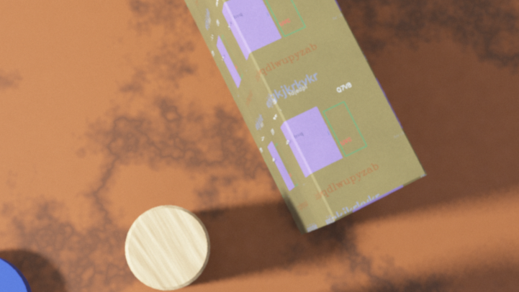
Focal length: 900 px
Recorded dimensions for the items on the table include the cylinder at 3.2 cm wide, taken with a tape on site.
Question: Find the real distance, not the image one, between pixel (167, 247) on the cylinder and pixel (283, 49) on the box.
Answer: Straight-line distance, pixel (167, 247) on the cylinder to pixel (283, 49) on the box: 8.8 cm.

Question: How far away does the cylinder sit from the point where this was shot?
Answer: Along the camera's viewing axis, the cylinder is 34.6 cm out.

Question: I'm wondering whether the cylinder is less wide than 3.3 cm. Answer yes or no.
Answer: yes

